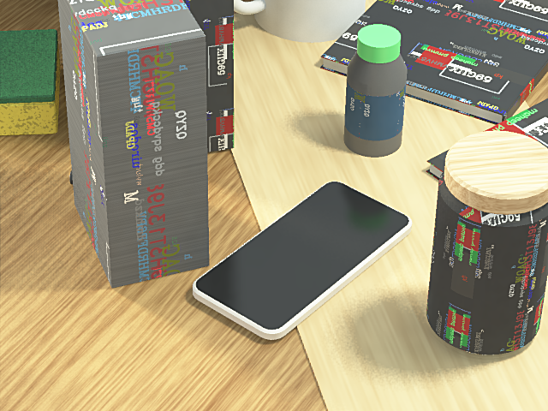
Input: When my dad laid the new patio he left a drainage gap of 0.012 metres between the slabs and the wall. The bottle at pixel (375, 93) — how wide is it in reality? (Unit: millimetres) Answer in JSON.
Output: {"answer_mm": 42}
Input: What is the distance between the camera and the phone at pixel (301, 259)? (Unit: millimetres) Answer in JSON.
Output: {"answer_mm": 1075}
